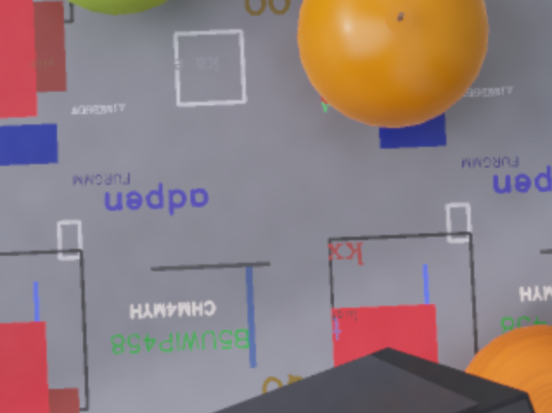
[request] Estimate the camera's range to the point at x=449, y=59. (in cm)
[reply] 77.3 cm
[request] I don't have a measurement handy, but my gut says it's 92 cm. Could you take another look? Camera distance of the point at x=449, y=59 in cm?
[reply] 77.3 cm
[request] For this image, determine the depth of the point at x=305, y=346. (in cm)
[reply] 83.6 cm
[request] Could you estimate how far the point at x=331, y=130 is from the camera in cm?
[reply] 84.1 cm
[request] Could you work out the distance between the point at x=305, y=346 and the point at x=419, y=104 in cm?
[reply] 13 cm
